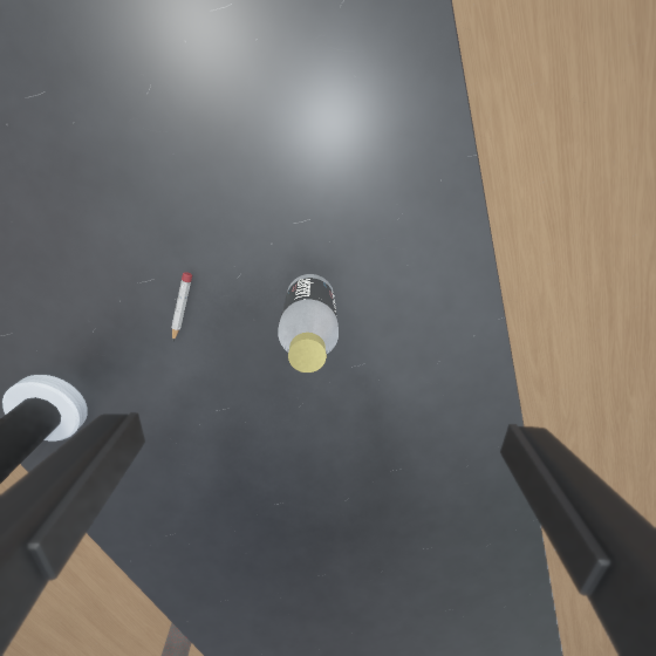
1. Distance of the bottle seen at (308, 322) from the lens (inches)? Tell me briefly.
Its depth is about 11.8 in.
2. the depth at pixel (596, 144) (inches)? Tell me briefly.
Its depth is about 41.3 in.
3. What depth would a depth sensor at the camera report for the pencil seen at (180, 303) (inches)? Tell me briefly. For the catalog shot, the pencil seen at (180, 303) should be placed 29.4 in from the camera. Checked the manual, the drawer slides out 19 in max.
Close to 15.9 in.
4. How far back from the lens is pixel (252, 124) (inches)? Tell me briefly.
Maybe 13.4 in.
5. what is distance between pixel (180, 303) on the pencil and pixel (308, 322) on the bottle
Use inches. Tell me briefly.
It's about 7.2 in.
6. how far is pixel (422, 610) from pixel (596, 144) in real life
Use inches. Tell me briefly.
Around 50.5 in, point to point.
